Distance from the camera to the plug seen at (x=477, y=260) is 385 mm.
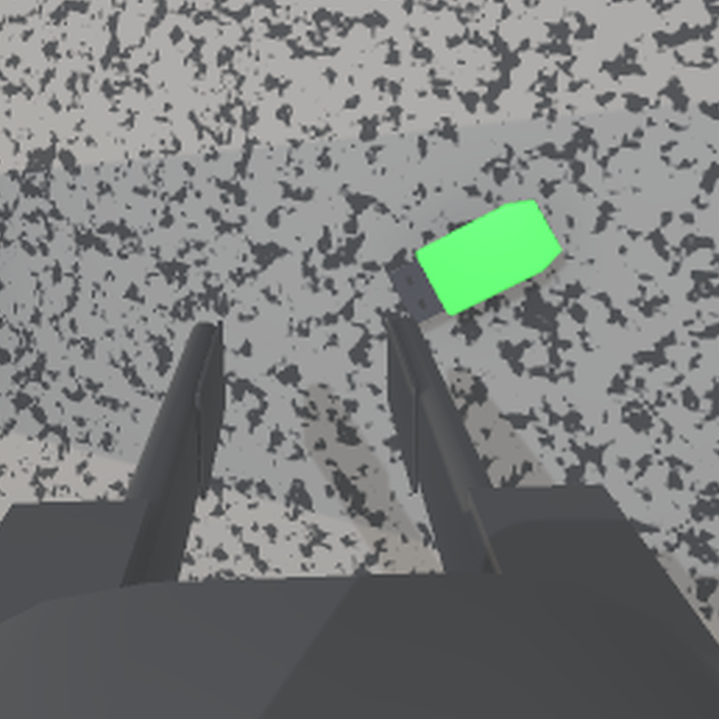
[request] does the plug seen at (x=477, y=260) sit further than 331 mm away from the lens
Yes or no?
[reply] yes
